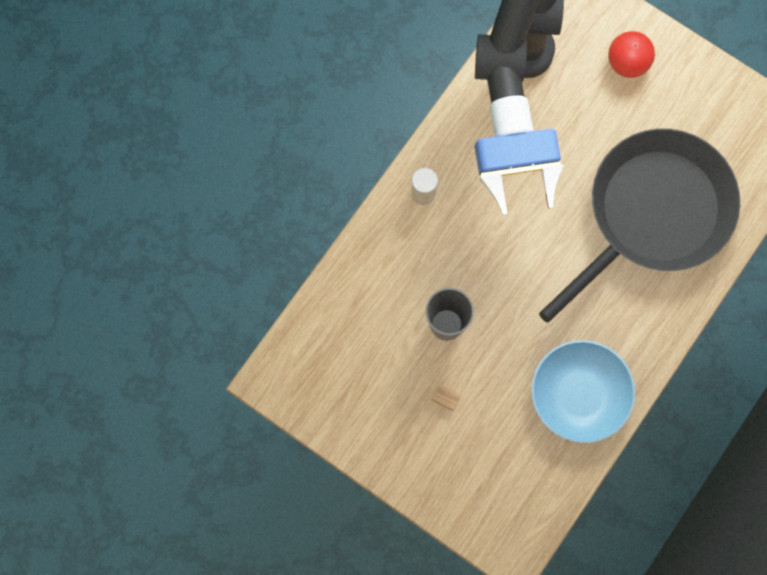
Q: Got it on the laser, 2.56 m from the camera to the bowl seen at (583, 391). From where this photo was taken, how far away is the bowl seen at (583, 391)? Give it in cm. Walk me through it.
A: Distance = 256.0 cm, as given
No estimate is needed, so the answer is 256.0 cm.
